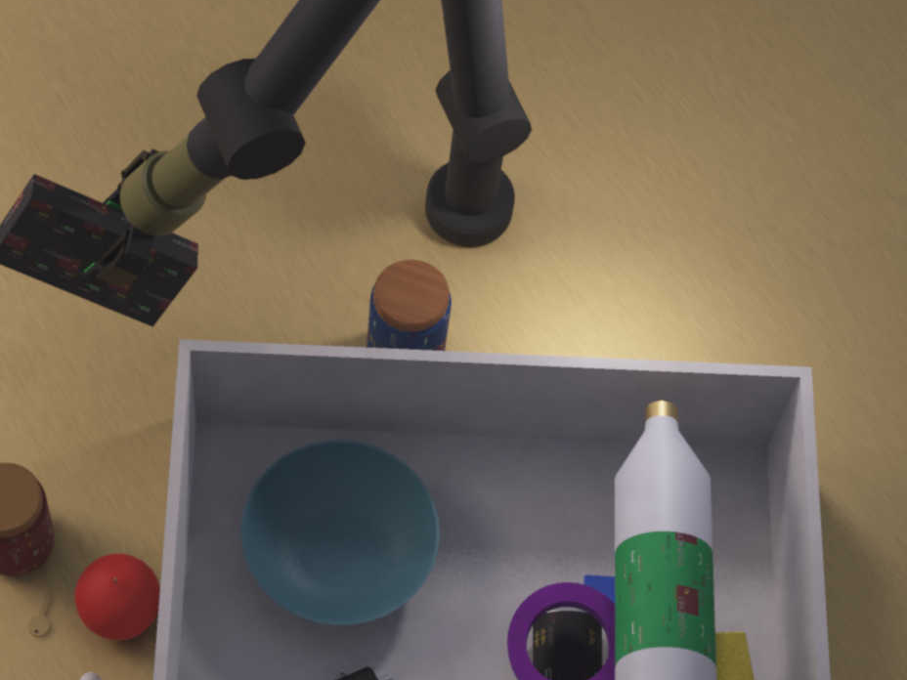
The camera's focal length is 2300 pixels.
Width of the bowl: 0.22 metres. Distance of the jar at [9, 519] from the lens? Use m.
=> about 2.49 metres
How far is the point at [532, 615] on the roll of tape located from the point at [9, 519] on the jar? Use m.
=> about 0.57 metres
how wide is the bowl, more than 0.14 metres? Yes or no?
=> yes
